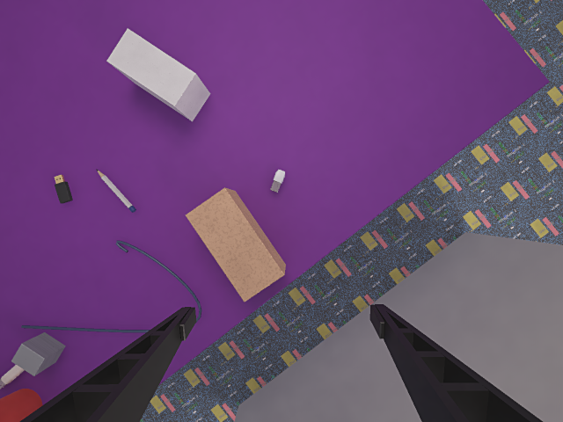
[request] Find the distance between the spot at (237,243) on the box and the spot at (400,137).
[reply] 0.292 metres
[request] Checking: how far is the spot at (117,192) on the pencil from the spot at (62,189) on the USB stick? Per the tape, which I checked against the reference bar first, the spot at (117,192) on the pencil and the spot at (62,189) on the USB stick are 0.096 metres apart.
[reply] 0.096 metres
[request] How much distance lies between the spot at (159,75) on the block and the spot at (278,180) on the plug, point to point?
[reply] 0.233 metres
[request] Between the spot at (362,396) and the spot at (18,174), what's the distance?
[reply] 0.886 metres
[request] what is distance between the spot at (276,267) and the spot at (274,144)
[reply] 0.208 metres
